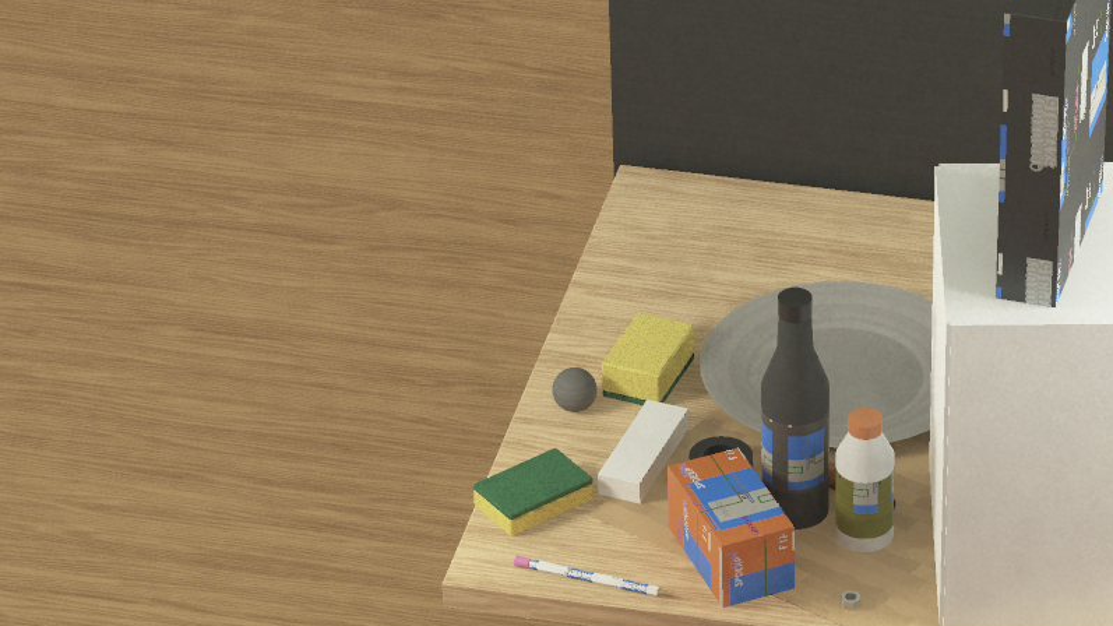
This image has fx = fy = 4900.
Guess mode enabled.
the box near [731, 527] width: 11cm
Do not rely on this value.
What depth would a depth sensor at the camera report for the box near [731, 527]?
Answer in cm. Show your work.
Actual size ≈ 9.3 cm
Endpoints: (687, 555), (772, 499)
Size in pixels = √((772 - 687)² + (555 - 499)²) = 102 px
Depth = focal length × actual size / size in pixels = 4900 × 9.3 / 102 = 446.8 cm
